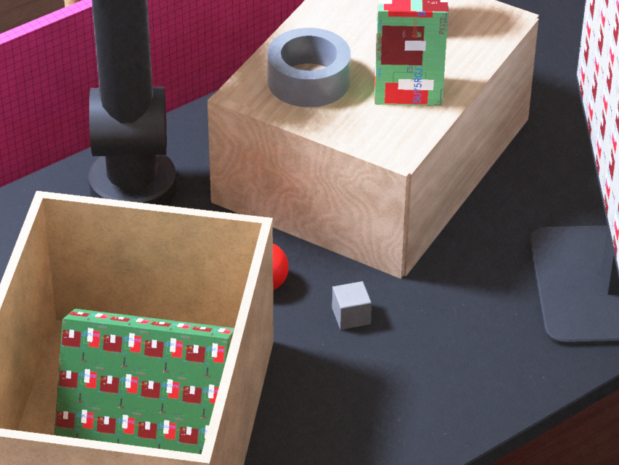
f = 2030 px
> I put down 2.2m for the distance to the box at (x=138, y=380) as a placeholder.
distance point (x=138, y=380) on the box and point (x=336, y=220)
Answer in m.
0.42
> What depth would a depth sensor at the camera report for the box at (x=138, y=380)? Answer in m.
2.46
